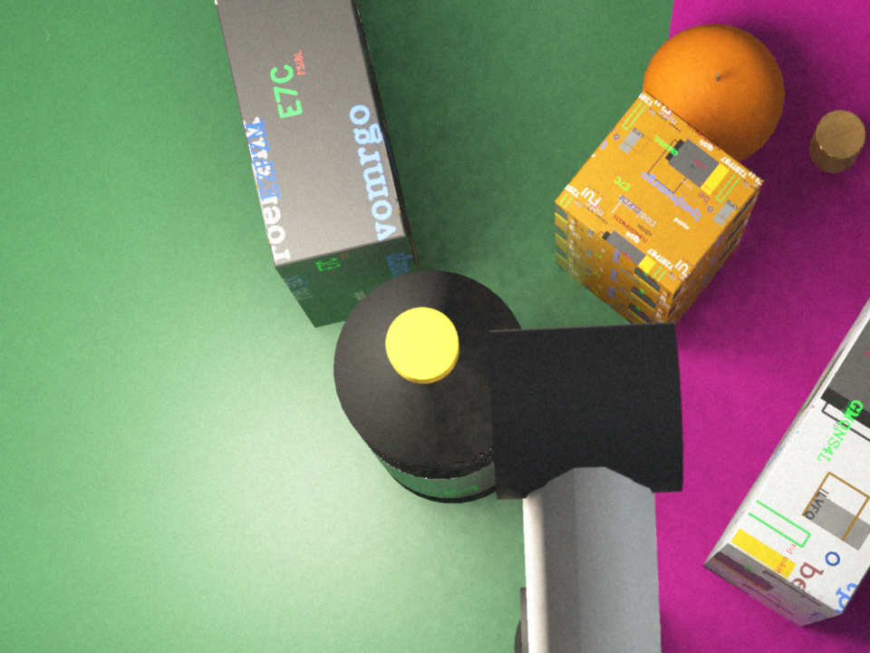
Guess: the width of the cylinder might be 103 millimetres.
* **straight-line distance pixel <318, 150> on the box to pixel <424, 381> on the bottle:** 167 millimetres
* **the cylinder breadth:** 25 millimetres
